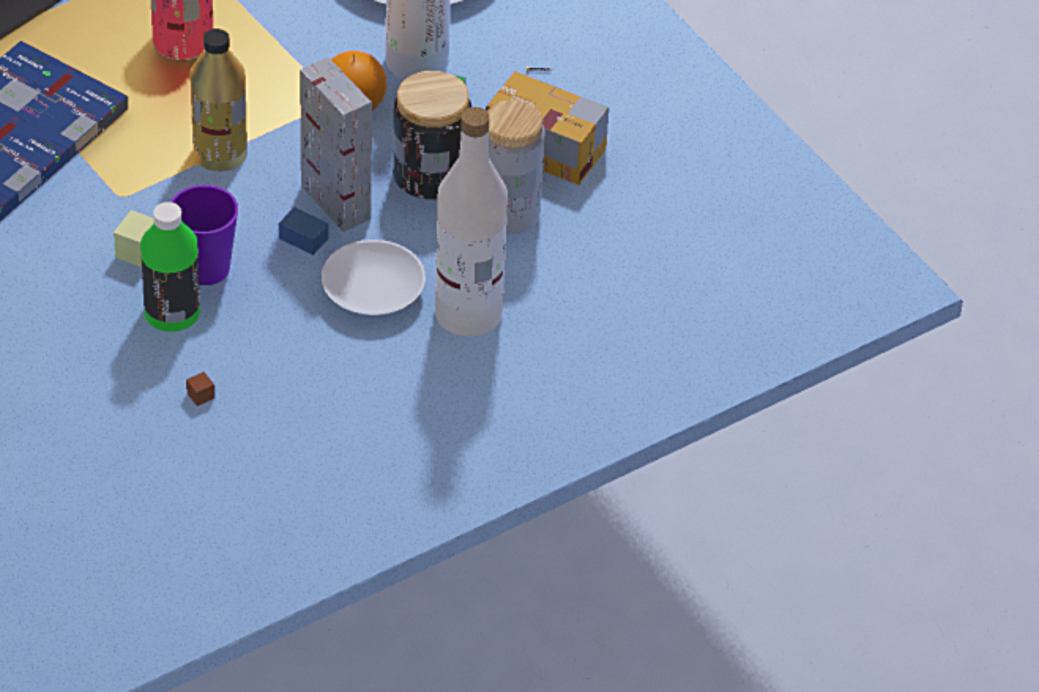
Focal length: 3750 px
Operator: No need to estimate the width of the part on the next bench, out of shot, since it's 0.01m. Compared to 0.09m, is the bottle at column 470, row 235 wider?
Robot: No
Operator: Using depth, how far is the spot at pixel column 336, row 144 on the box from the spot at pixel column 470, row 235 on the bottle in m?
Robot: Roughly 0.23m
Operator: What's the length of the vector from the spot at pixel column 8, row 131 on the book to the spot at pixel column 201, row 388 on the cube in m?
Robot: Roughly 0.47m
